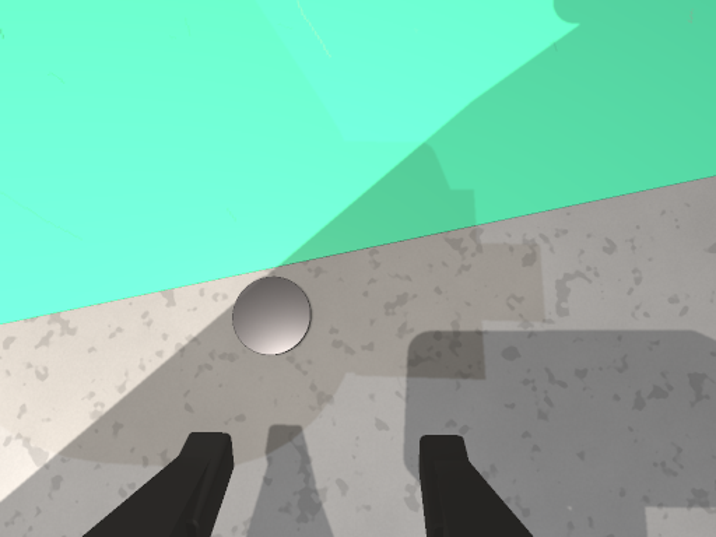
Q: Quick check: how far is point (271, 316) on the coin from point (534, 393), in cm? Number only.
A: 8.6
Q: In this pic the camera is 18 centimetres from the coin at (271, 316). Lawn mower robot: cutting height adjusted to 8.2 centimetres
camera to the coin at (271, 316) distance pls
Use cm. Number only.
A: 18
